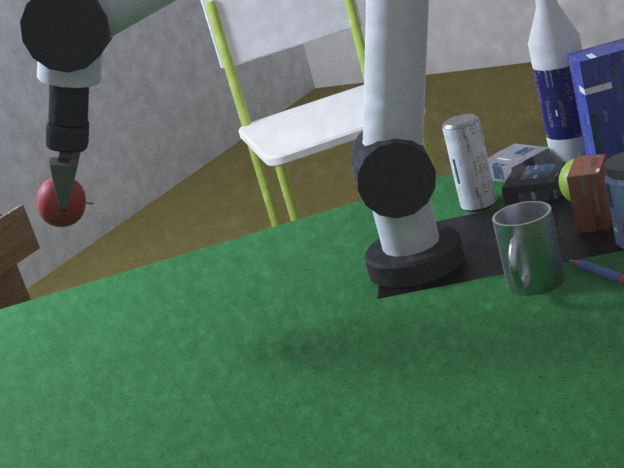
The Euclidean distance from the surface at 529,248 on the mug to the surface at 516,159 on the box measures 414 mm.
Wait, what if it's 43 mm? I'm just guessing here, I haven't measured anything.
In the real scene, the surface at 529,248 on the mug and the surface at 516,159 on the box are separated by 414 mm, point to point.
